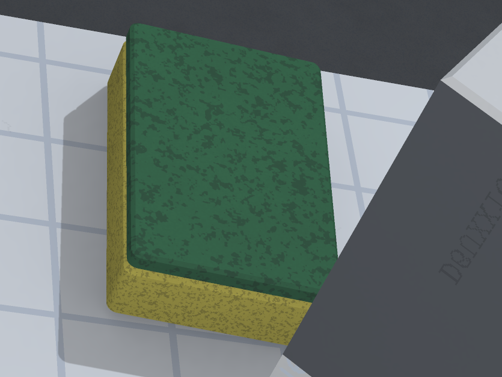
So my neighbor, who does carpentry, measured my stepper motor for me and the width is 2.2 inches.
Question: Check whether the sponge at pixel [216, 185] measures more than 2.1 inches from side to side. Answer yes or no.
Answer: yes

